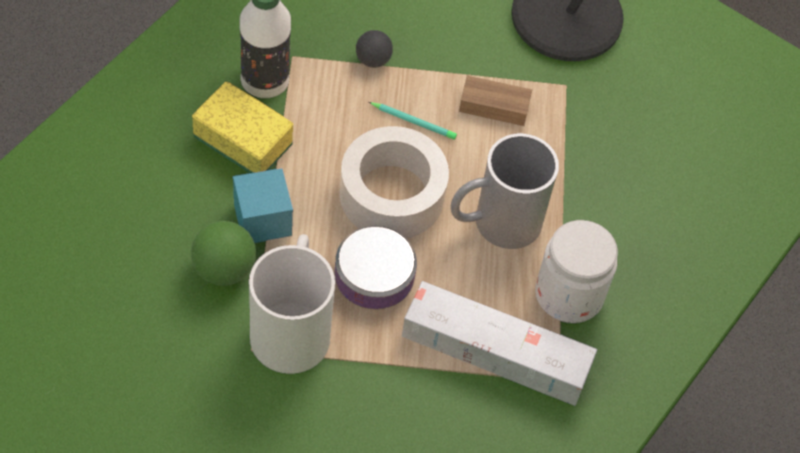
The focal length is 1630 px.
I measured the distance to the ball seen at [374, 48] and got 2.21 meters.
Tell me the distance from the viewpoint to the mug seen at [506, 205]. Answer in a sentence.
Along the camera's viewing axis, the mug seen at [506, 205] is 2.03 meters out.
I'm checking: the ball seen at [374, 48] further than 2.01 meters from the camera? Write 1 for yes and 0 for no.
1
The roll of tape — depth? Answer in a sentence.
In camera coordinates, the roll of tape has a depth of 2.14 meters.
